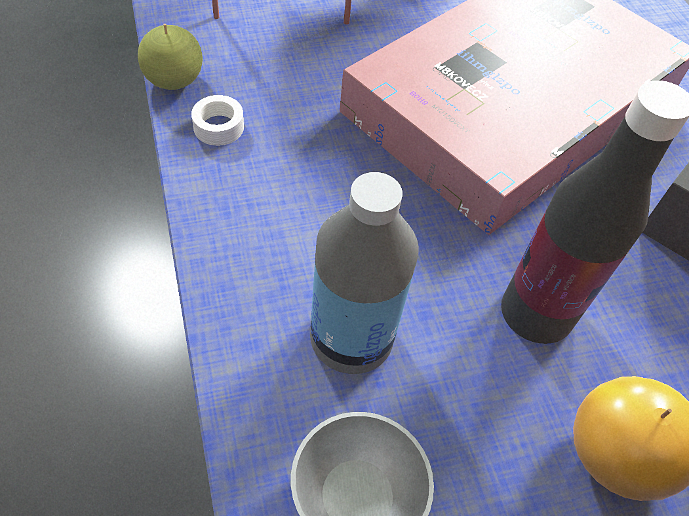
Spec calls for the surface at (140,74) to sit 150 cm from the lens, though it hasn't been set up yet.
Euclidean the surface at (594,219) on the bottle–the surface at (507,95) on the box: 24 cm
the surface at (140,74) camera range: 180 cm
